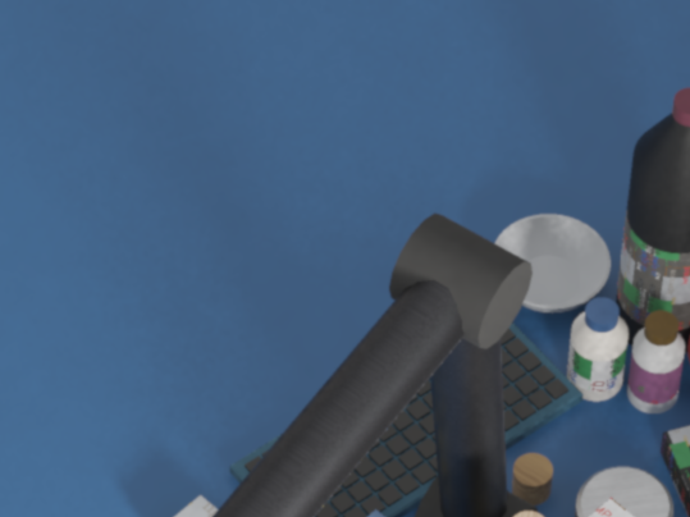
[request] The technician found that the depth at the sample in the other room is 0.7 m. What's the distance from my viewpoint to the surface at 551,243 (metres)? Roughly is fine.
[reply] Around 3 m.
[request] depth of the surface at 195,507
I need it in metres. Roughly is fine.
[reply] Around 2.8 m.
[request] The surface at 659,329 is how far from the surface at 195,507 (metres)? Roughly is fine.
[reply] Around 0.4 m.
